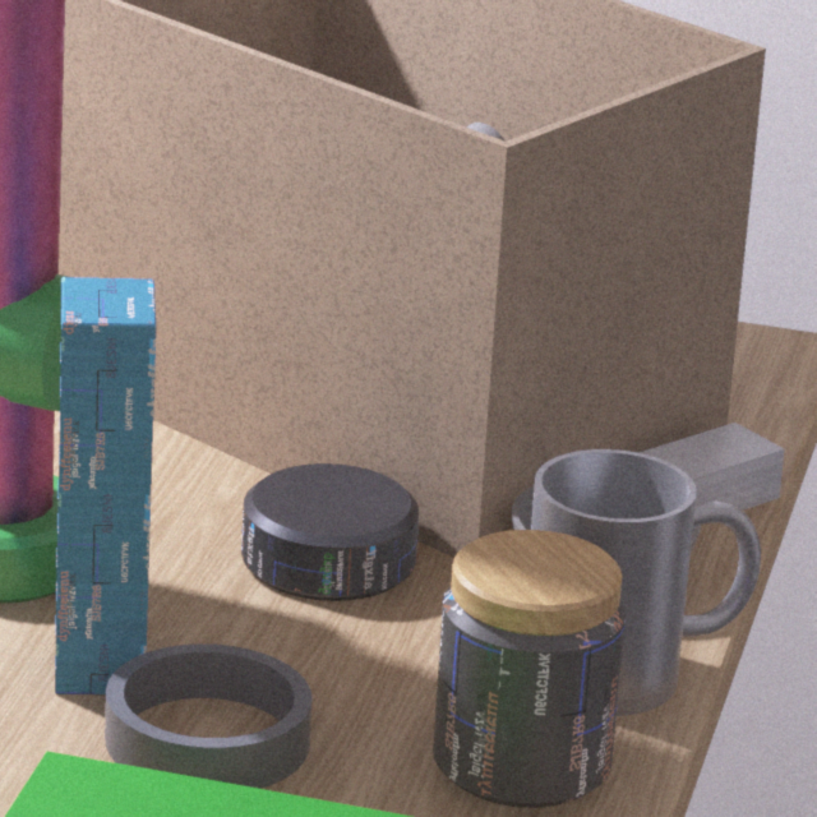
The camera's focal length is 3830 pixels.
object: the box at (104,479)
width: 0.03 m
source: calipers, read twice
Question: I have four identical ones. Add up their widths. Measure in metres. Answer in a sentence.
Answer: It works out to 0.12 m.

